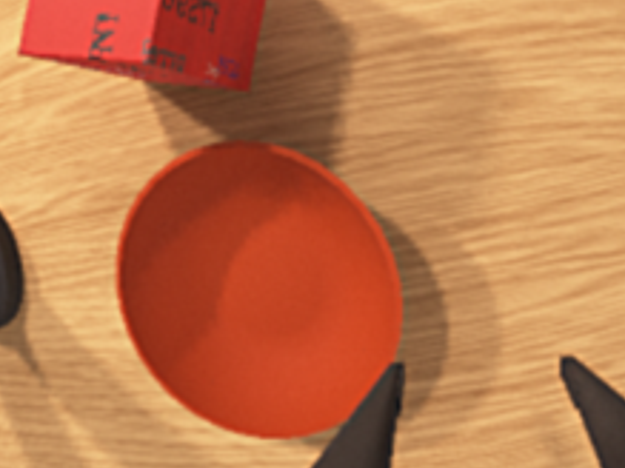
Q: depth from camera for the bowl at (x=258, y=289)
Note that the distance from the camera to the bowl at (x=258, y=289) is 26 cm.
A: 26 cm
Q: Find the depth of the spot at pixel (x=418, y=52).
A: 22.6 cm
